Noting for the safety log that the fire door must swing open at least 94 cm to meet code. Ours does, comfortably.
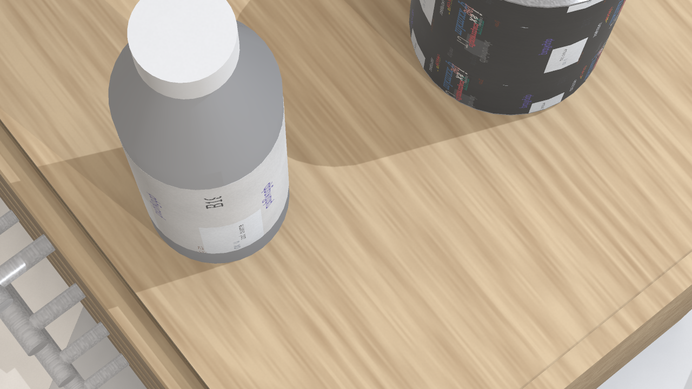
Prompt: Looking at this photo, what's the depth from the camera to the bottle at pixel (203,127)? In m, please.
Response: 0.454 m

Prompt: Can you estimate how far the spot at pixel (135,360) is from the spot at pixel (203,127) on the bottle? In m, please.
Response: 0.258 m

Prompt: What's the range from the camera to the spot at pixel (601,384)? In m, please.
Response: 0.91 m

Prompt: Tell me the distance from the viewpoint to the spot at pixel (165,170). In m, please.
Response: 0.471 m

